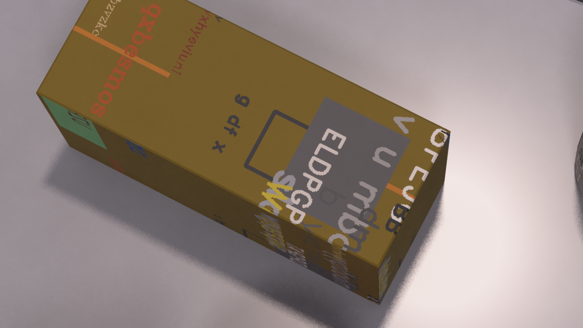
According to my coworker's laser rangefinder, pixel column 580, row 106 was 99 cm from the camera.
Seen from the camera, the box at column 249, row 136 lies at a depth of 89.1 cm.
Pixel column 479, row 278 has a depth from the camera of 97.3 cm.
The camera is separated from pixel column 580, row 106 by 99 cm.
